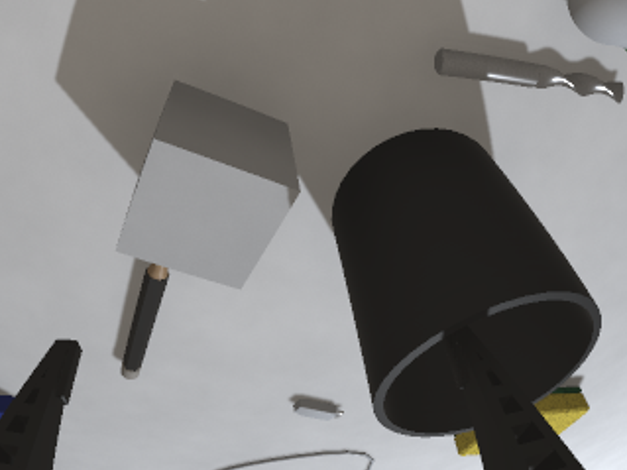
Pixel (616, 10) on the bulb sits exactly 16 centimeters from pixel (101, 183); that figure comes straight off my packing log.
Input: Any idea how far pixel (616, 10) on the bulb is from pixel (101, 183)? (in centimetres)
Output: 16
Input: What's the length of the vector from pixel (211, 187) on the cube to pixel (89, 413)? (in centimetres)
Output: 19.9
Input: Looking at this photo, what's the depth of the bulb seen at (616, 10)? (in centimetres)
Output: 9.5
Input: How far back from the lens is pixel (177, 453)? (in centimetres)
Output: 26.8
